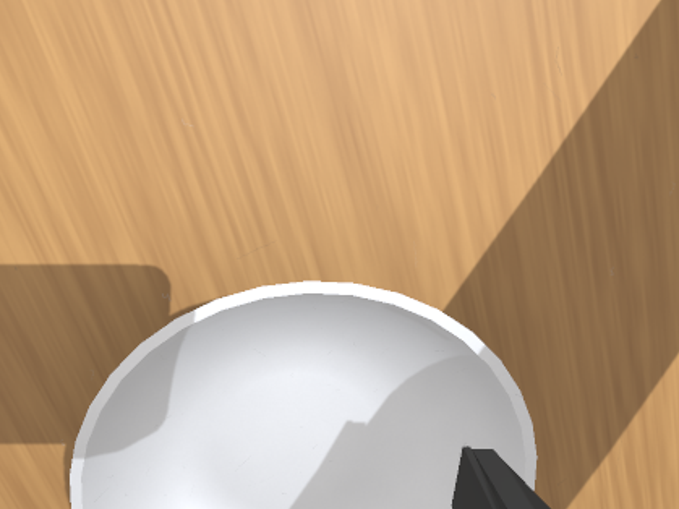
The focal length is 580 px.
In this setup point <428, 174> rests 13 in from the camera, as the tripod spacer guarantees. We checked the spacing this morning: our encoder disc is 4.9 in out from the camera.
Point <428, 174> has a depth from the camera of 13 in.
